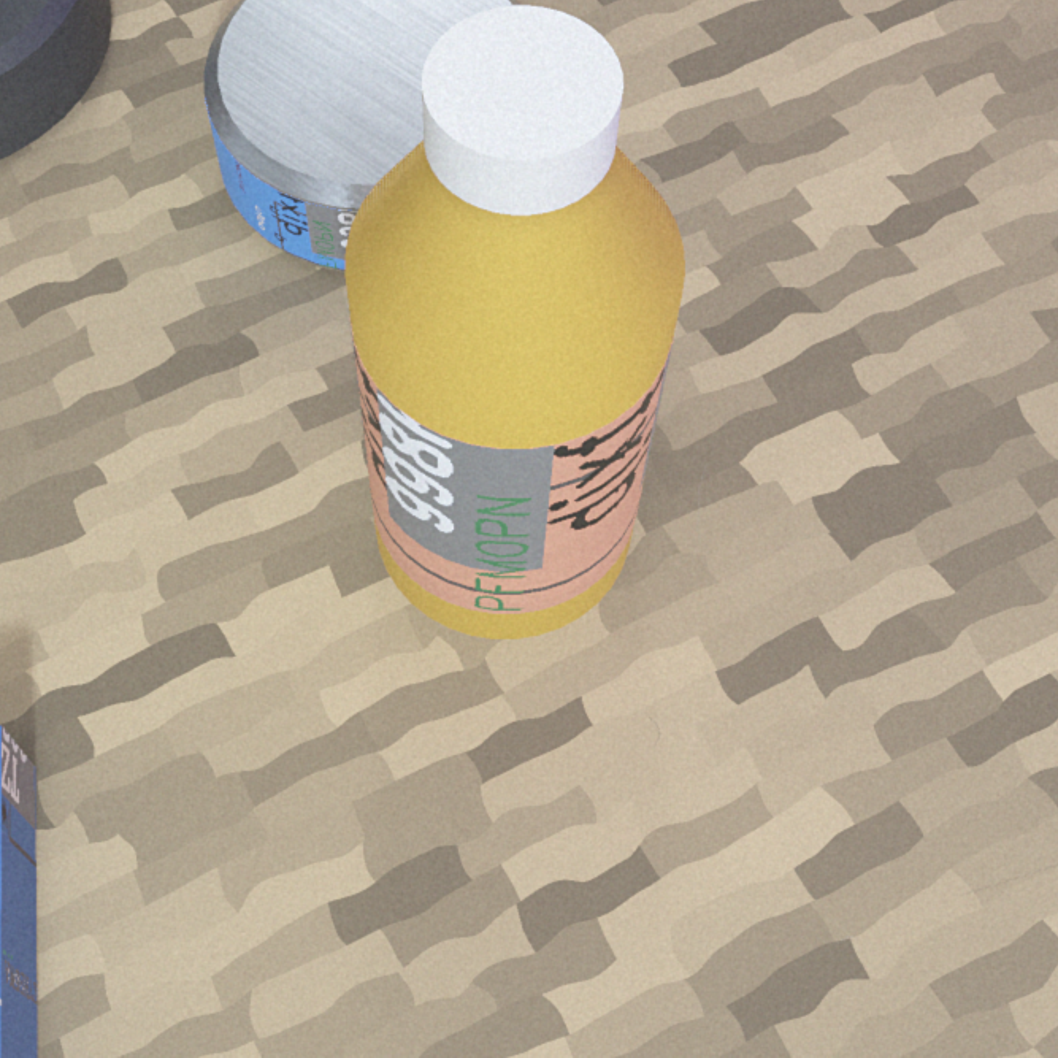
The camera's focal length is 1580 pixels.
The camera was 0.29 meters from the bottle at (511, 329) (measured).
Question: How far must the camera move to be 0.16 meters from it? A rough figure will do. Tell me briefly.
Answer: Going by the figure you gave, it's 0.13 meters.

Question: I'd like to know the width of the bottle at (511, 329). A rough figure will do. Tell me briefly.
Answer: 0.06 meters wide.

